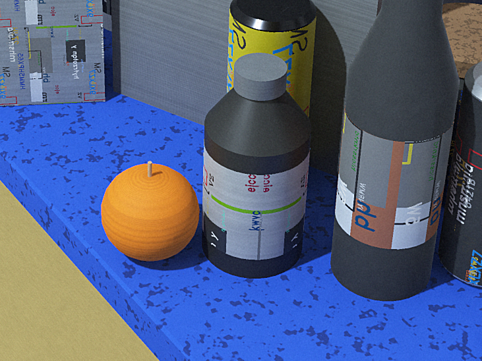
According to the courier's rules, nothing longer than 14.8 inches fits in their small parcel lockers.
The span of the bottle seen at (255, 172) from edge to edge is 2.4 inches.
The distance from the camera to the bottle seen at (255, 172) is 27.1 inches.
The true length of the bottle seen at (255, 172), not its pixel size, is 5.5 inches.
